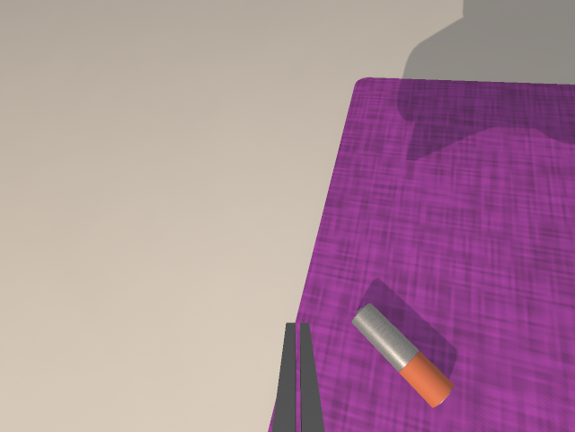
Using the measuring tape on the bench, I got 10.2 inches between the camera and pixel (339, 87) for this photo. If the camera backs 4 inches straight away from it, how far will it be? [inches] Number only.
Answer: 14.2
